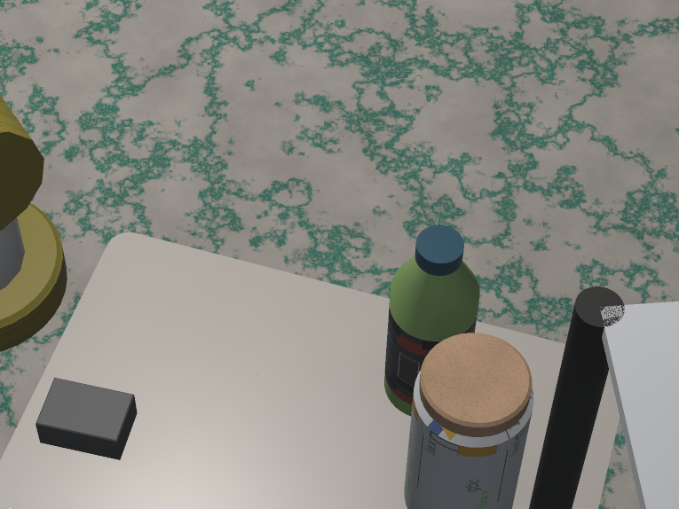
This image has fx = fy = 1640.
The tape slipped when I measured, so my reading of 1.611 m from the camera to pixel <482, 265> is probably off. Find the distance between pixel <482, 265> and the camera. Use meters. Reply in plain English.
Roughly 1.215 m from the viewpoint.

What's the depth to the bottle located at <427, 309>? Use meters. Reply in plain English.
Depth: 1.037 m.

